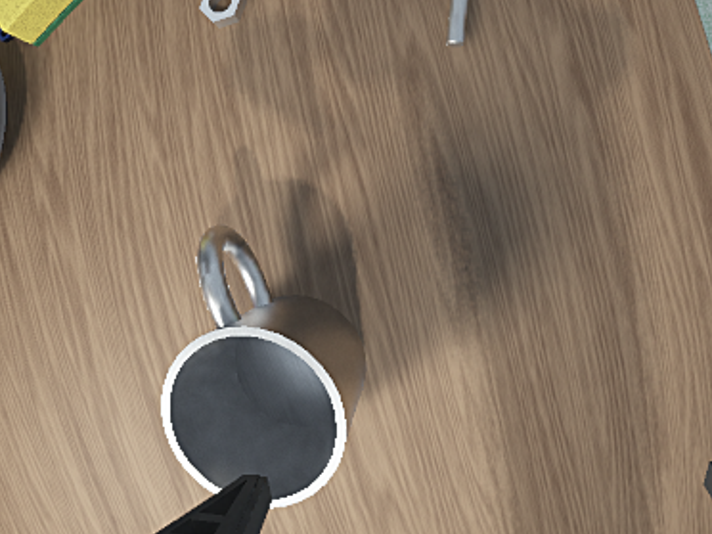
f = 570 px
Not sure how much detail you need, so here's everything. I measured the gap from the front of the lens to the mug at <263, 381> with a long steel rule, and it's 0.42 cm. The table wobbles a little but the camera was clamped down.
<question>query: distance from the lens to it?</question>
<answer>That 0.42 cm doesn't fit this picture. I'd estimate 27.1 cm.</answer>
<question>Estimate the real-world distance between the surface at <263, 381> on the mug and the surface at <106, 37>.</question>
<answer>19.7 cm</answer>
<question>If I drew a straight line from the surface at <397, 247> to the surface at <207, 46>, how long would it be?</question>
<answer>13.8 cm</answer>
